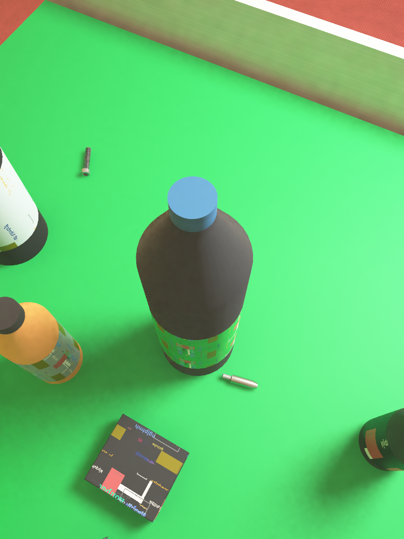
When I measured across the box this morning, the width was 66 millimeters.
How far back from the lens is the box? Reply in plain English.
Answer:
The distance from the camera to the box is 386 millimeters.
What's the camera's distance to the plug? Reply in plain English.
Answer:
Seen from the camera, the plug lies at a depth of 429 millimeters.
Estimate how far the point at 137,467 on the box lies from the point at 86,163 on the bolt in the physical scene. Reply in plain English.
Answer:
Measured in 3D, the distance from the point at 86,163 on the bolt to the point at 137,467 on the box is 330 millimeters.
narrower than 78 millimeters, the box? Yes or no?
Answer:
Yes.
